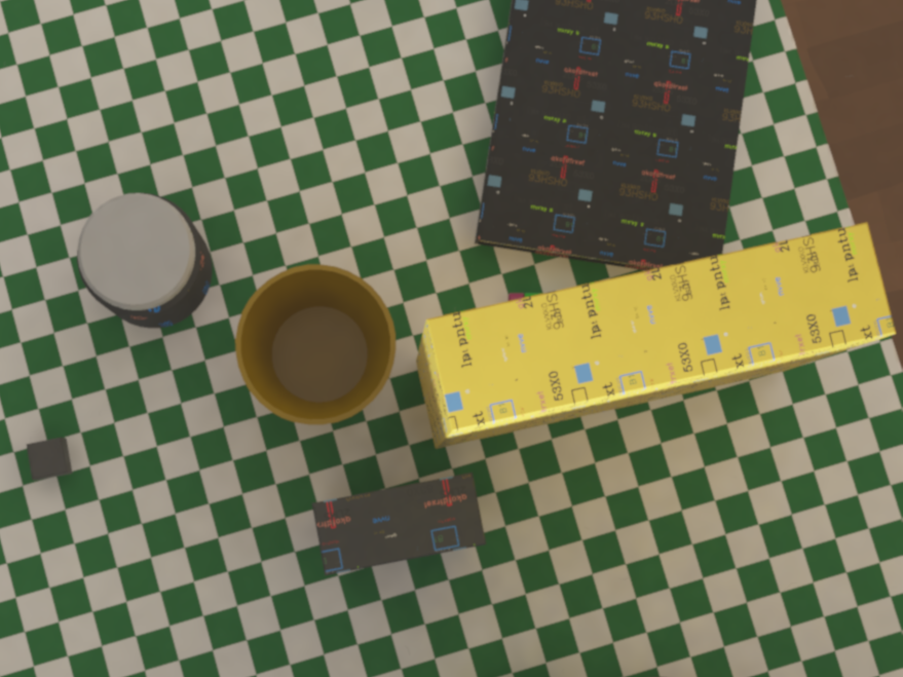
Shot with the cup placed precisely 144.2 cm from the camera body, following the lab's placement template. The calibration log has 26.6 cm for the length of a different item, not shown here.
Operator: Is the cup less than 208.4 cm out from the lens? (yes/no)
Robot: yes
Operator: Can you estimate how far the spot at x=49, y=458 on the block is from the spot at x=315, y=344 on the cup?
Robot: 19.1 cm
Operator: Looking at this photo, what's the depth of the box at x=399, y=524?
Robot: 124.1 cm
